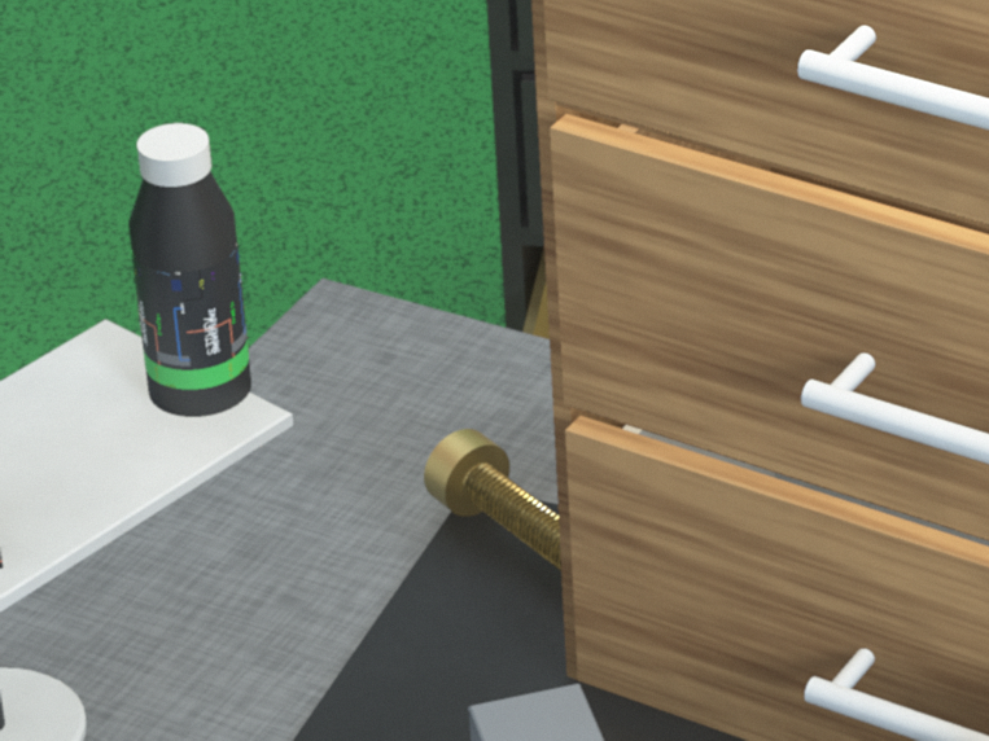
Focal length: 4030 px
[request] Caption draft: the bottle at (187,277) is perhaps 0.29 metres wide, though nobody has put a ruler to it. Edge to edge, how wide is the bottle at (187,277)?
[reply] 0.04 metres
